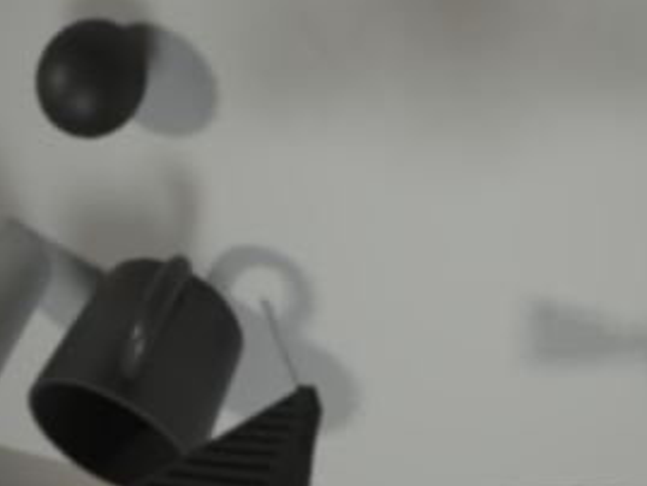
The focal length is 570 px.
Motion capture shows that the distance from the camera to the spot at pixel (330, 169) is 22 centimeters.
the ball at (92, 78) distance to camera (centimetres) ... 18
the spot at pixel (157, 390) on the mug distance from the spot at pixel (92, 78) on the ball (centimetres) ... 12
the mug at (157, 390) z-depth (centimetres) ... 22
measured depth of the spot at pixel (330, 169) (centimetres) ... 22
